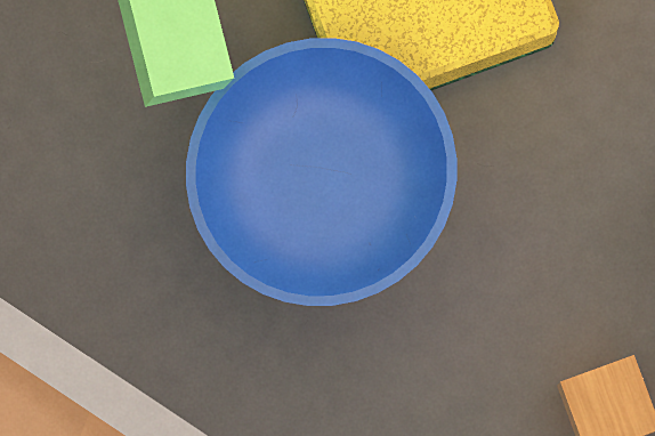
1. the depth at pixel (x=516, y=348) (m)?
Its depth is about 1.15 metres.
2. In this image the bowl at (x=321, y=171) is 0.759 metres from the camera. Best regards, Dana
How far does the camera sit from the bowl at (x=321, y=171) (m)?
The stated value is 0.759 metres.
